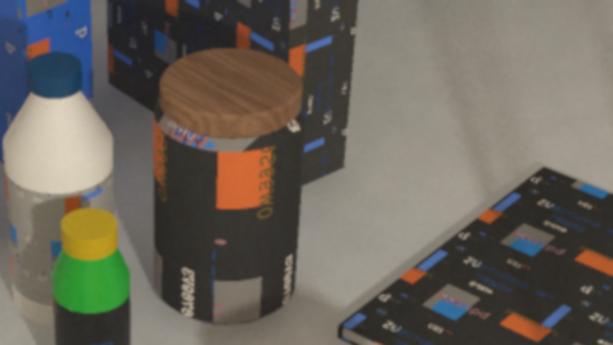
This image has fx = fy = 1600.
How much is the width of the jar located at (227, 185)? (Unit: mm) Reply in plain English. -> Measured across, the jar located at (227, 185) comes to 84mm.
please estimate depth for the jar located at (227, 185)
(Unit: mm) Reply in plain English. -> The camera is separated from the jar located at (227, 185) by 884mm.
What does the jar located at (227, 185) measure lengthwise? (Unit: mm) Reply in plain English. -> The longest visible dimension of the jar located at (227, 185) is 159mm.
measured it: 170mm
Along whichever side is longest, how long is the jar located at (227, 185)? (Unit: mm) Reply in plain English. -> The overall length of the jar located at (227, 185) works out to 170mm.
